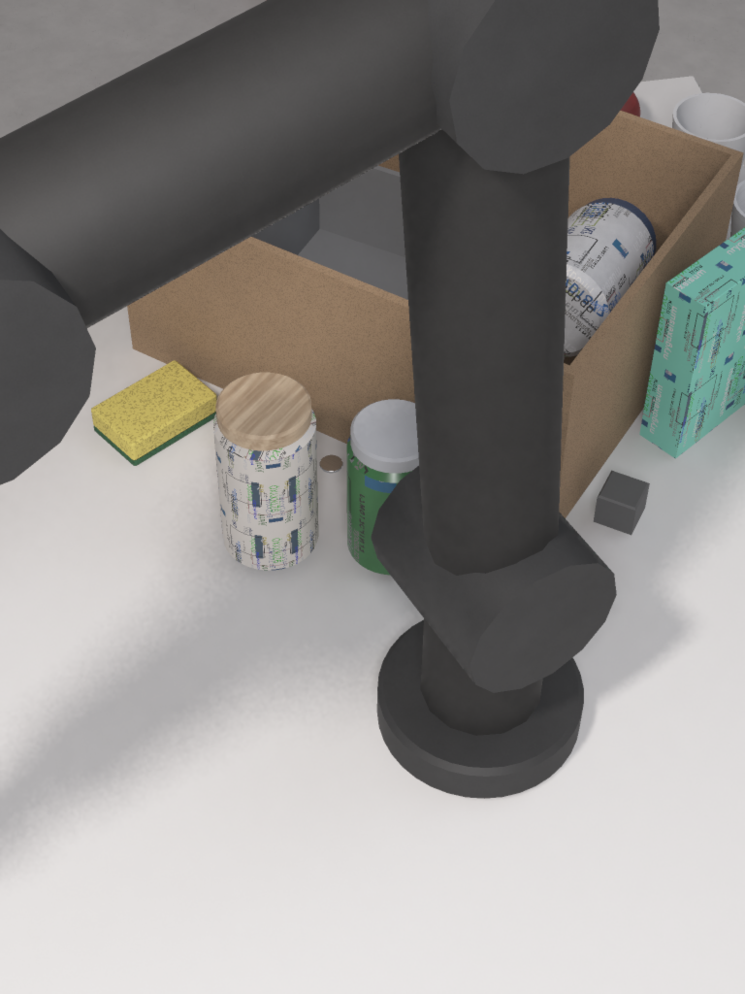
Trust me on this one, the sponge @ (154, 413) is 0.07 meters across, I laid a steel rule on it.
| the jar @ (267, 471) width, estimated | 0.08 meters |
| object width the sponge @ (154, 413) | 0.07 meters |
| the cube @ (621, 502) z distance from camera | 1.51 meters |
